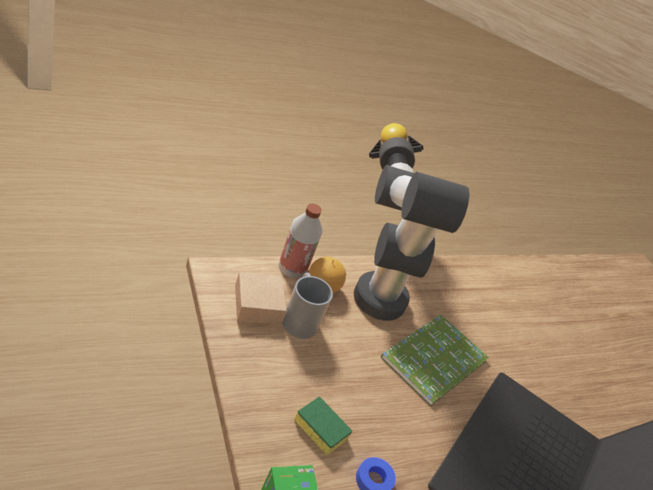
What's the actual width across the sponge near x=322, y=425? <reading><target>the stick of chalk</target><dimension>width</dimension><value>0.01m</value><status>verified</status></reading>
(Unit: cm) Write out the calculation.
Distance ≈ 121.6 cm
Endpoints: (310, 436), (335, 413)
Apparent size = √((335 - 310)² + (436 - 413)²) = 34 px
Focal length ≈ 710 px
Physical size = distance × apparent size / focal length = 121.6 × 34 / 710 = 5.8 cm
